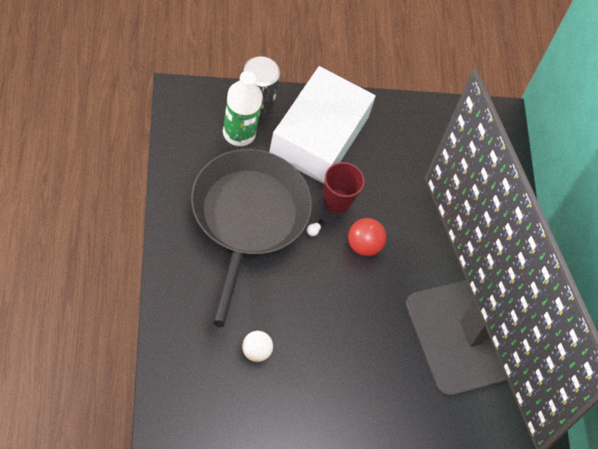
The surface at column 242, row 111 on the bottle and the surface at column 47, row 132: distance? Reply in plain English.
About 1.08m, straight-line.
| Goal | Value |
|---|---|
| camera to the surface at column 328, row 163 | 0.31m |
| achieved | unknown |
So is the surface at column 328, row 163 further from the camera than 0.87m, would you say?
yes
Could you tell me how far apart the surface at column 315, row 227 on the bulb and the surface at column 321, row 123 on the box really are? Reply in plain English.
Looks like 0.22m.
